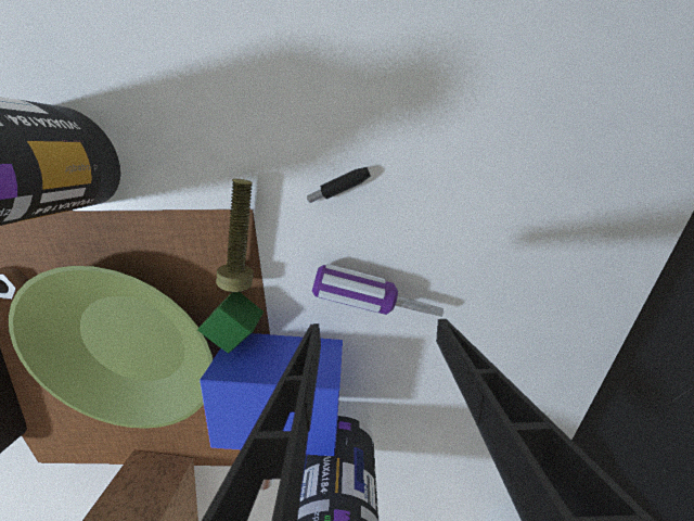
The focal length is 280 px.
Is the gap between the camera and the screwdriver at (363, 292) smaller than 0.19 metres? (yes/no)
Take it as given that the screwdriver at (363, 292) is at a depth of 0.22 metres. No
